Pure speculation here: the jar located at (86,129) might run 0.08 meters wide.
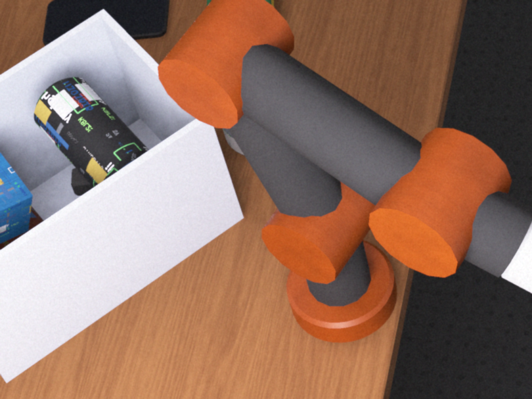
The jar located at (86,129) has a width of 0.07 meters.
